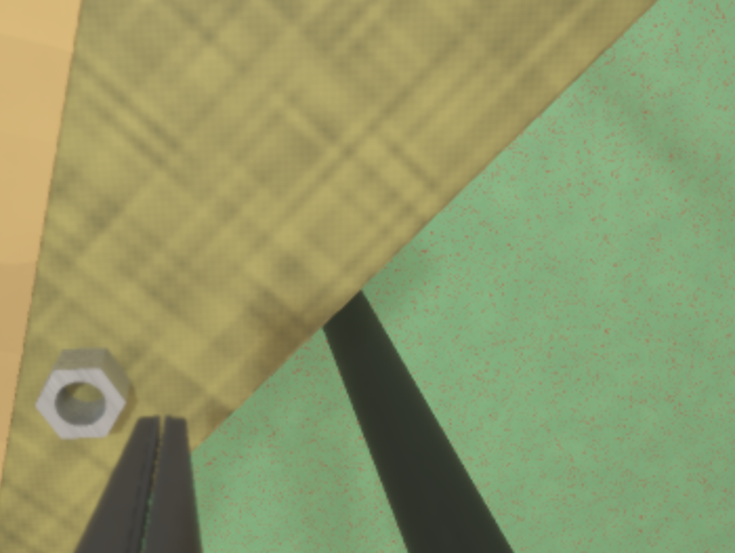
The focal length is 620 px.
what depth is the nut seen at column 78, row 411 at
Depth: 6 inches.
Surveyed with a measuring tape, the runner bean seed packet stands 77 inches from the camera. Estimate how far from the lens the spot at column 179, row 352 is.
It's about 6.2 inches away.
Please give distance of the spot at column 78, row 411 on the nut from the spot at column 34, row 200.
Just about 2.2 inches.
